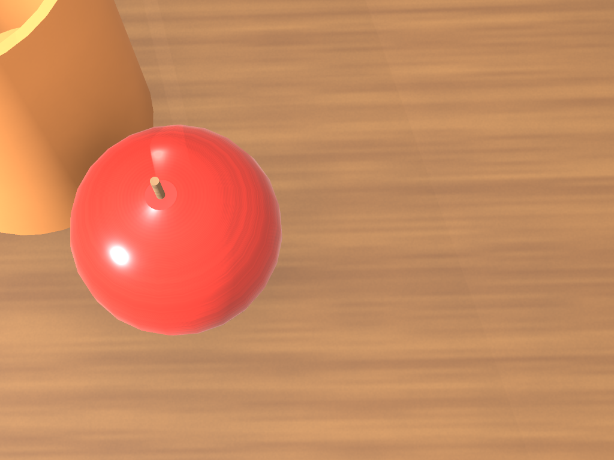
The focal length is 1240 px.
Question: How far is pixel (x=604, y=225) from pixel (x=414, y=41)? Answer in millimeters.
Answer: 88 millimeters

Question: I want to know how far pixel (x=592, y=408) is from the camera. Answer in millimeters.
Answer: 371 millimeters

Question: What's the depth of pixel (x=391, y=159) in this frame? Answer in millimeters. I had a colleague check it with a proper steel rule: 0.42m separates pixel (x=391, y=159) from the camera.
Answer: 420 millimeters

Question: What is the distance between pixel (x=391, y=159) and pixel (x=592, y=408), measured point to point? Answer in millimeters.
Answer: 105 millimeters

